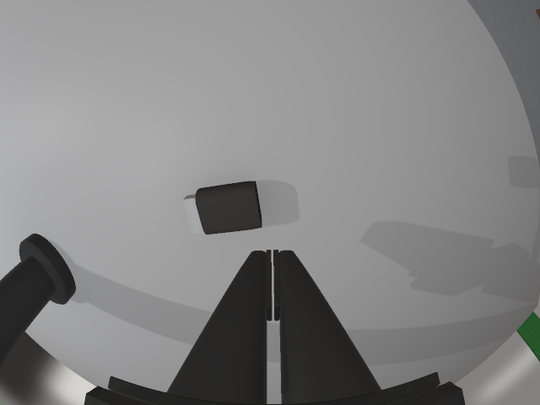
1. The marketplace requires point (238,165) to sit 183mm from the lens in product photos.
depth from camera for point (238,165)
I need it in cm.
13.8
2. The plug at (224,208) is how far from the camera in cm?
13.1
